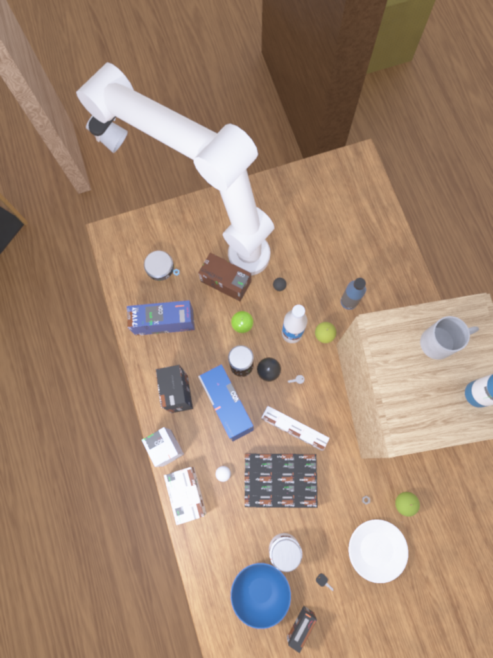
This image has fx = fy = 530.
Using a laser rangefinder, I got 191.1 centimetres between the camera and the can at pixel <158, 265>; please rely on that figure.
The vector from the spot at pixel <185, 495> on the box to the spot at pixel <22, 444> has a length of 153.5 centimetres.
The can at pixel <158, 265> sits 191.1 centimetres from the camera.
